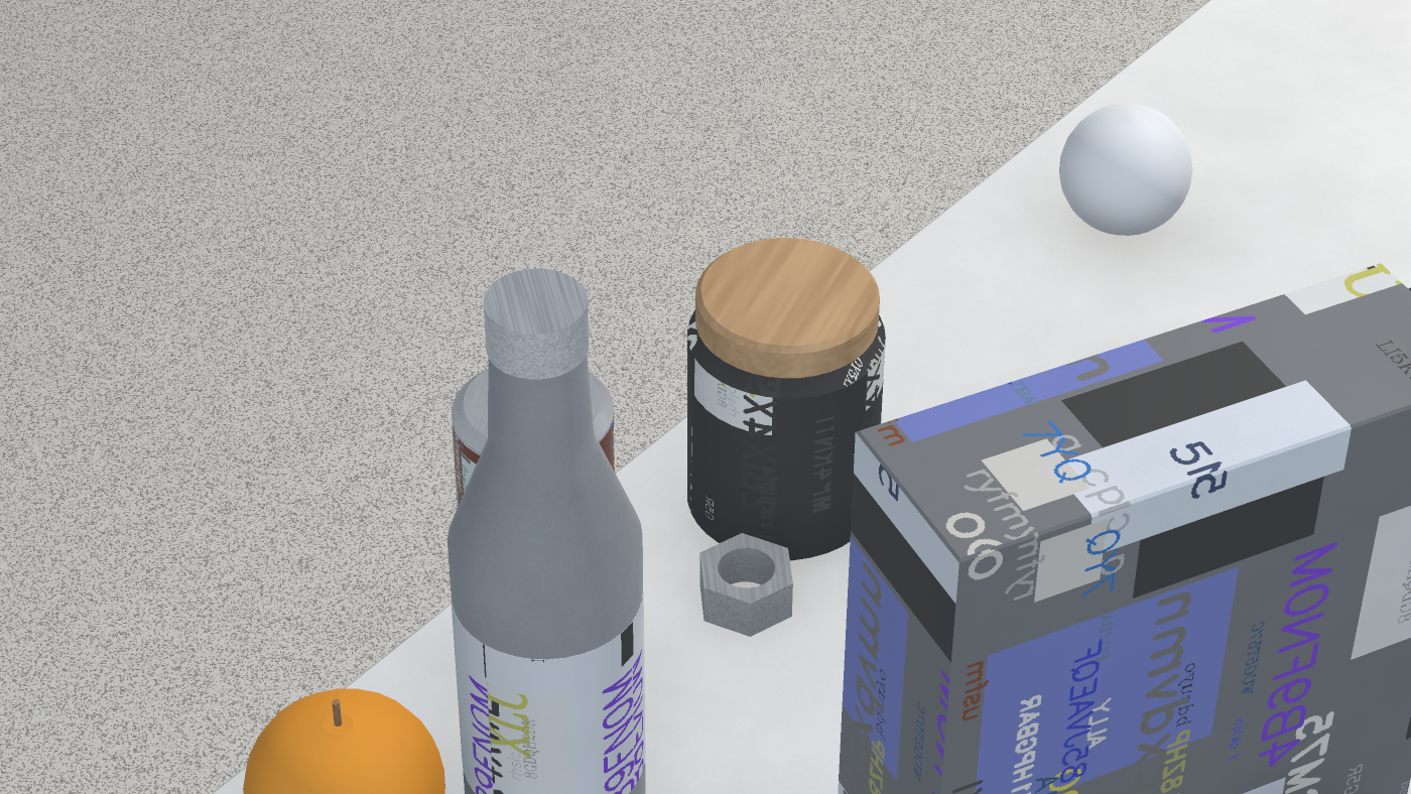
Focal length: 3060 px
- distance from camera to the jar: 107.4 cm
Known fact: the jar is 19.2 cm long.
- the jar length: 19.2 cm
